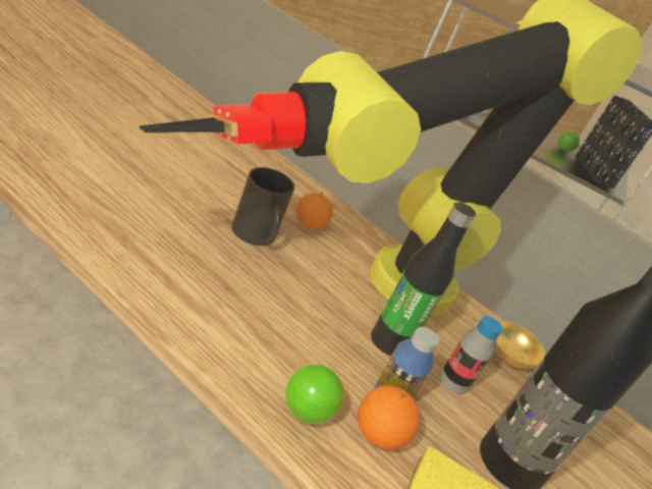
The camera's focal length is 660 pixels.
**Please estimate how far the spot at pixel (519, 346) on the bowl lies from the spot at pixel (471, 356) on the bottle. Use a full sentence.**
Between the spot at pixel (519, 346) on the bowl and the spot at pixel (471, 356) on the bottle, the distance is 7.8 inches.

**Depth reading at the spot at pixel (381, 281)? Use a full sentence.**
The distance from the camera to the spot at pixel (381, 281) is 39.6 inches.

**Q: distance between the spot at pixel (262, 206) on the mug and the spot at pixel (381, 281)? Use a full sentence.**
The direct distance between the spot at pixel (262, 206) on the mug and the spot at pixel (381, 281) works out to 8.4 inches.

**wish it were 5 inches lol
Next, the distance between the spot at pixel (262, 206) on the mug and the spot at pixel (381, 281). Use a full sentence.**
Between the spot at pixel (262, 206) on the mug and the spot at pixel (381, 281), the distance is 8.4 inches.

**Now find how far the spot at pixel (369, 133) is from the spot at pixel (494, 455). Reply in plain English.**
Straight-line distance, the spot at pixel (494, 455) to the spot at pixel (369, 133): 16.1 inches.

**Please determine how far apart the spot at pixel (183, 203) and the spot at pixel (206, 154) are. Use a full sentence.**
The Euclidean distance from the spot at pixel (183, 203) to the spot at pixel (206, 154) measures 6.8 inches.

